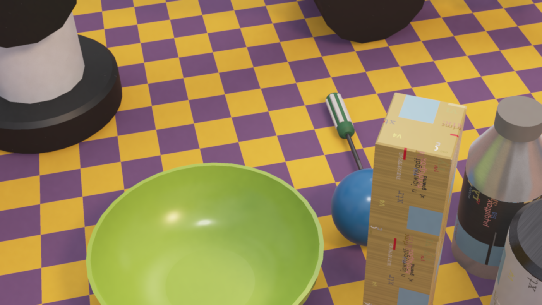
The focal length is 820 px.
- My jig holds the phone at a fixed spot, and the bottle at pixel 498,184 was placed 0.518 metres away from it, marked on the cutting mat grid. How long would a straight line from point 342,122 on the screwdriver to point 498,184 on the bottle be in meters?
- Approx. 0.192 metres.
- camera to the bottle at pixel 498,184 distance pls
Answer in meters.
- 0.518 metres.
